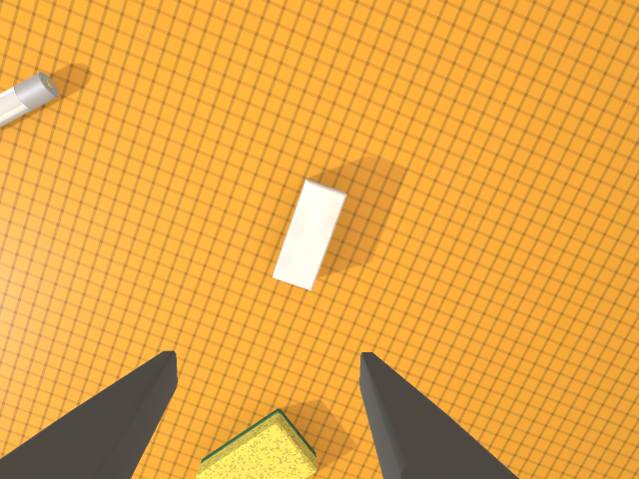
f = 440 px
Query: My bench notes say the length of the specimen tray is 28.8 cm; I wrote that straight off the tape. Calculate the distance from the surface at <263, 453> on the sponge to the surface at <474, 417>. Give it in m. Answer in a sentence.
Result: Taking depth into account, the surface at <263, 453> on the sponge and the surface at <474, 417> are 0.203 meters apart.
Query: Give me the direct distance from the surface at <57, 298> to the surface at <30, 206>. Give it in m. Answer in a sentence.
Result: The segment joining the surface at <57, 298> and the surface at <30, 206> has a length of 0.086 meters.
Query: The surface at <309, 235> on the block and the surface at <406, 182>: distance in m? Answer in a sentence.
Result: The straight-line distance between the surface at <309, 235> on the block and the surface at <406, 182> is 0.1 meters.
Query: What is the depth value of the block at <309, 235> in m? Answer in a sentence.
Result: The block at <309, 235> has a depth from the camera of 0.352 meters.
